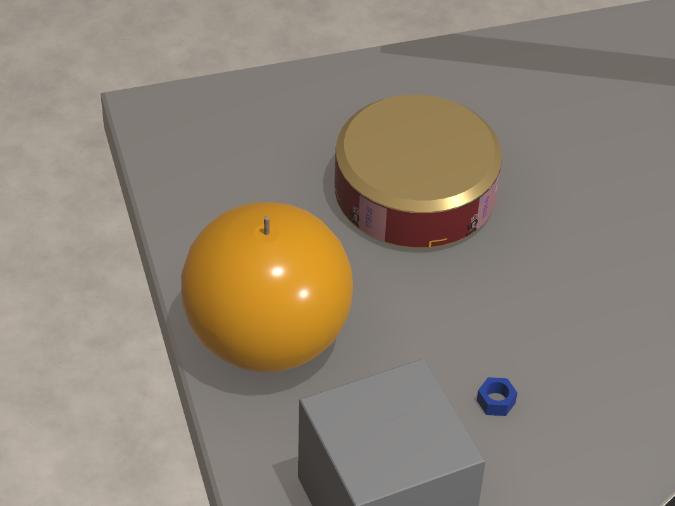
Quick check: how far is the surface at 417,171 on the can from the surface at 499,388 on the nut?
123mm.
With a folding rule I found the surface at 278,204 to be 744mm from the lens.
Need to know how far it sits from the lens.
744mm.
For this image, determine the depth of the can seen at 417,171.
802mm.
